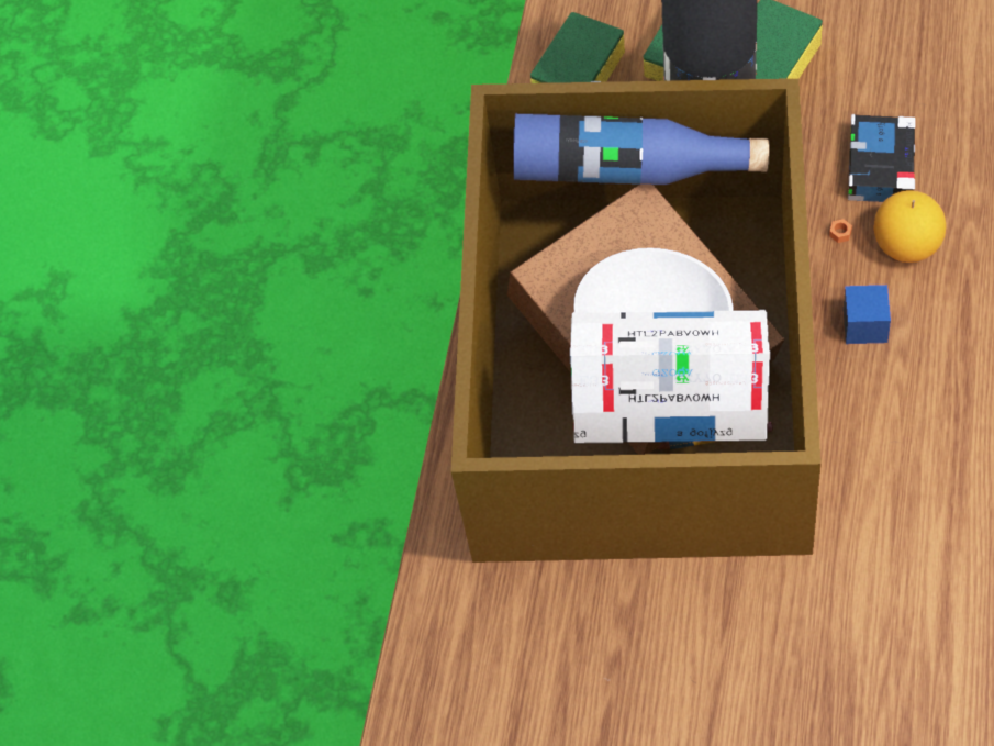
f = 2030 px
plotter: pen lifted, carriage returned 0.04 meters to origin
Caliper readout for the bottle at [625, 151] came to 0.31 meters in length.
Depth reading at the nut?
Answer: 2.65 meters
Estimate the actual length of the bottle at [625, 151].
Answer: 0.31 meters
